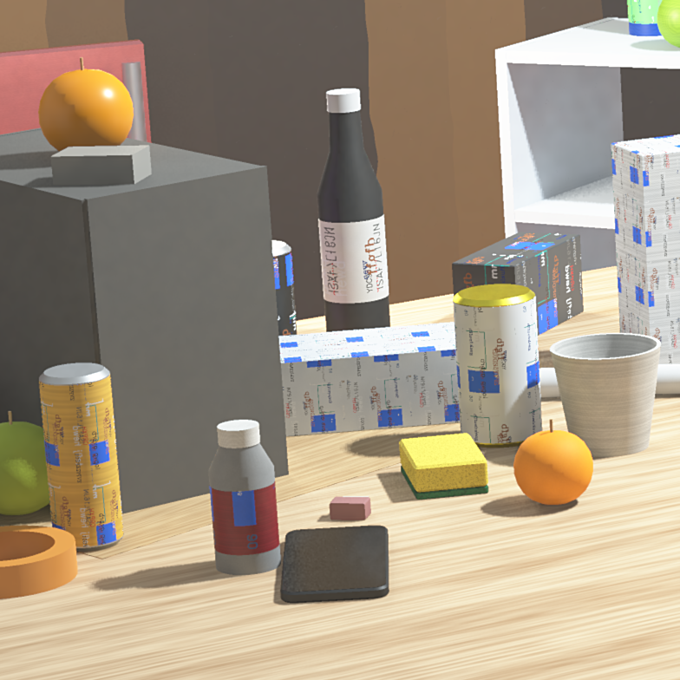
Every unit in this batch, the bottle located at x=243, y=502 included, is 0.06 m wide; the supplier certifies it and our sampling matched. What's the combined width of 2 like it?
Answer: 0.12 m
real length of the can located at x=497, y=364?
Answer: 0.17 m
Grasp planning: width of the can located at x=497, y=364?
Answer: 0.08 m
